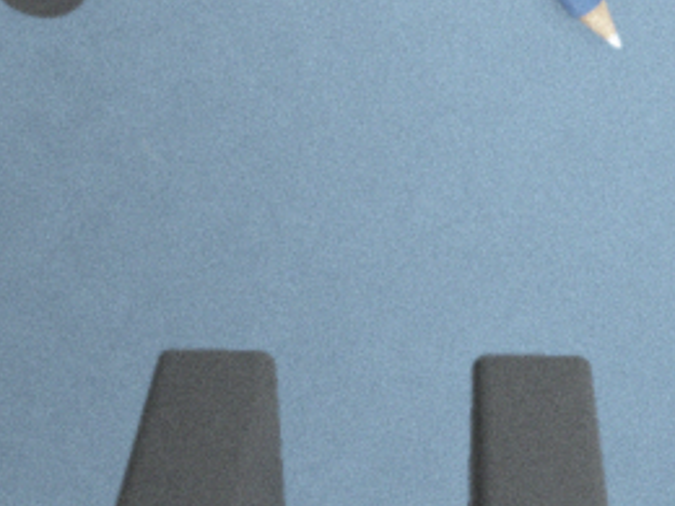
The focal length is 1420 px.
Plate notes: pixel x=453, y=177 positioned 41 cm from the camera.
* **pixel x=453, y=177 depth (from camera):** 41 cm
